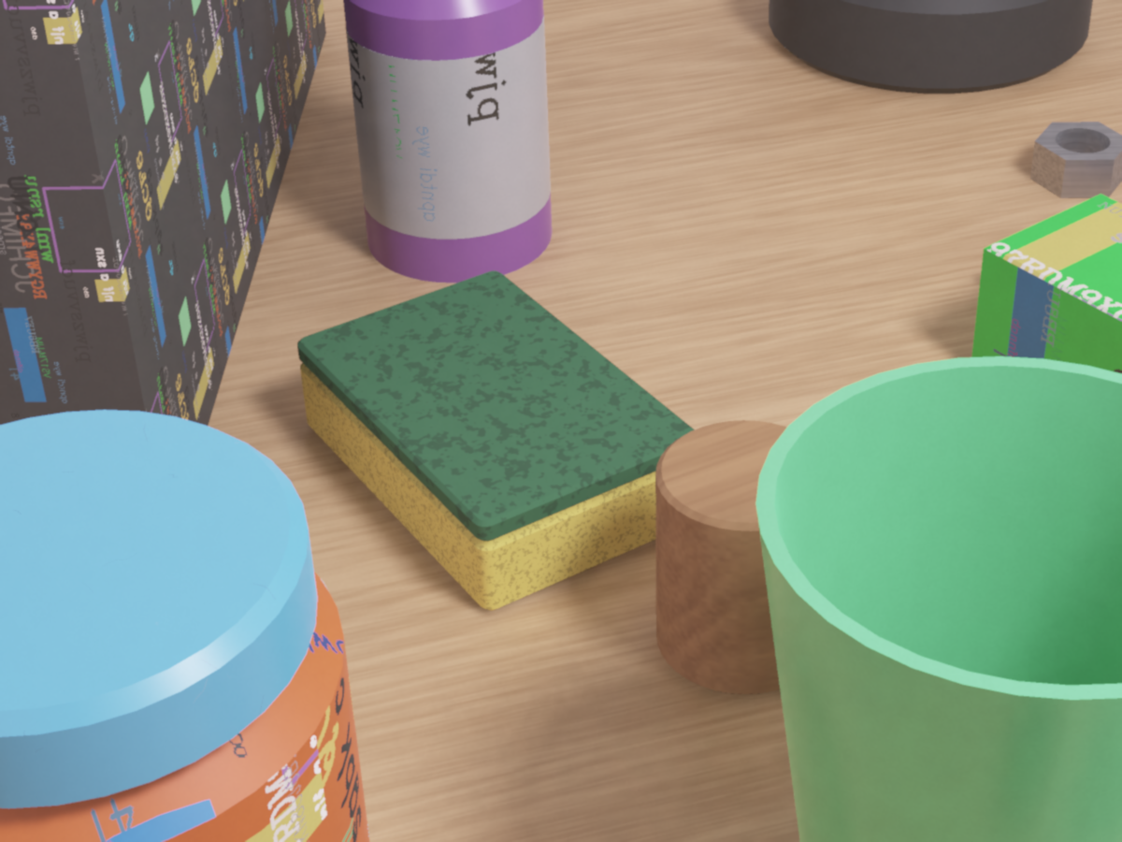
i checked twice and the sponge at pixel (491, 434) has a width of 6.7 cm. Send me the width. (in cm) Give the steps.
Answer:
Real size: about 6.7 cm (as stated)
No estimate is needed, so the answer is 6.7 cm.
